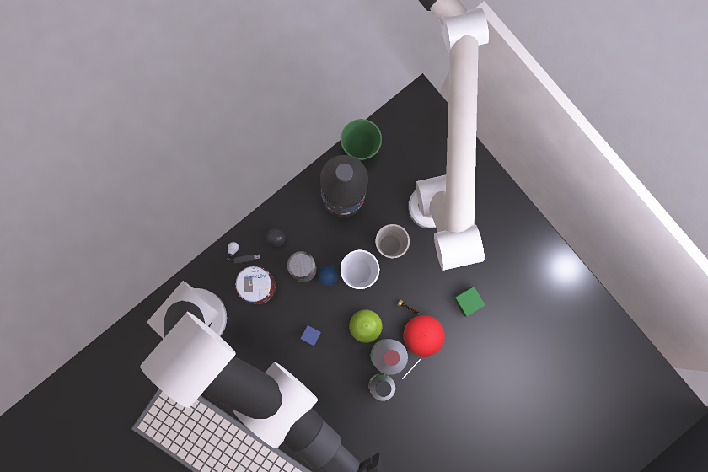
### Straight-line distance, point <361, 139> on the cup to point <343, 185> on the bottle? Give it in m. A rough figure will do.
Approximately 0.3 meters.

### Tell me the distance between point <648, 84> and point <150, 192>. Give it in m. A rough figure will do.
Approximately 1.4 meters.

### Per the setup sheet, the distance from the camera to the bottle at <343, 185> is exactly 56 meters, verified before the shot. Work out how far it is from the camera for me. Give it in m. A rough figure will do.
About 1.7 meters, going by the photo. Is 56 meters a typo?

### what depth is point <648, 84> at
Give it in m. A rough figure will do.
Approximately 2.8 meters.

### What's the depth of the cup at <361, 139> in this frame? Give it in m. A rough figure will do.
Approximately 2 meters.

